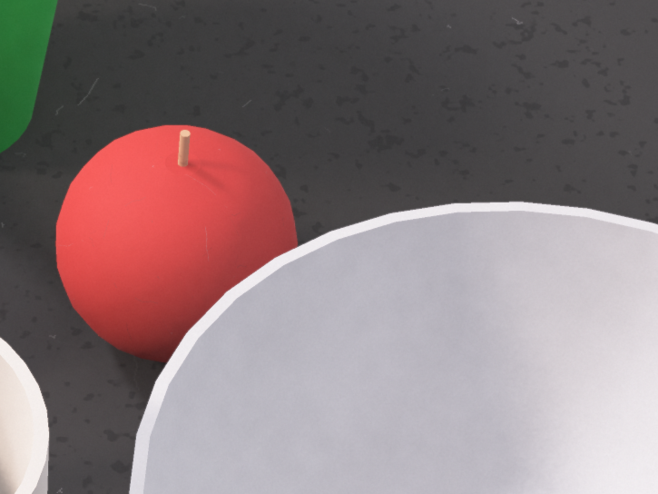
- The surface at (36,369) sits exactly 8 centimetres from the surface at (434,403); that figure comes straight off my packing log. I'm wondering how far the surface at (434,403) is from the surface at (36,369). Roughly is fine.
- 8 centimetres
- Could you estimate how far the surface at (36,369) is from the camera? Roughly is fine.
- 52 centimetres
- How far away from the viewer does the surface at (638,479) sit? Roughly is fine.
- 50 centimetres
